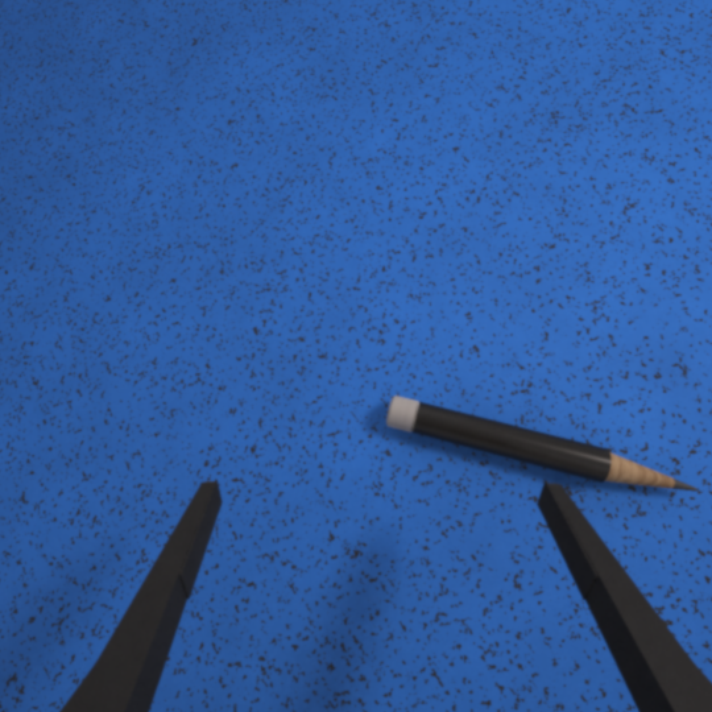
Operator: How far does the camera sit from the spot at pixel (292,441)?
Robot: ~0.2 m
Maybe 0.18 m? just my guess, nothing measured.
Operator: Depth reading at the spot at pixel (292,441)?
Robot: ~0.2 m
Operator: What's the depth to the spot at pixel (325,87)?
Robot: ~0.27 m
